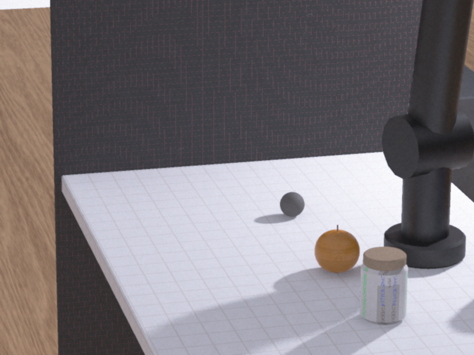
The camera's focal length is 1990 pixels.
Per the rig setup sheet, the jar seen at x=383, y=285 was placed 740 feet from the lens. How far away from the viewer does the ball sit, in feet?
It's roughly 10.3 feet from the lens.

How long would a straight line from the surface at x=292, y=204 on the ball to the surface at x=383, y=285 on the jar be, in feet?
I'd say 1.5 feet.

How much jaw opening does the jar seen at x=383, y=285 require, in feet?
I'd put it at 0.2 feet.

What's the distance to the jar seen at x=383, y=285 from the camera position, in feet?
I think there's been a mix-up: it looks like 8.9 feet, not 740 feet.

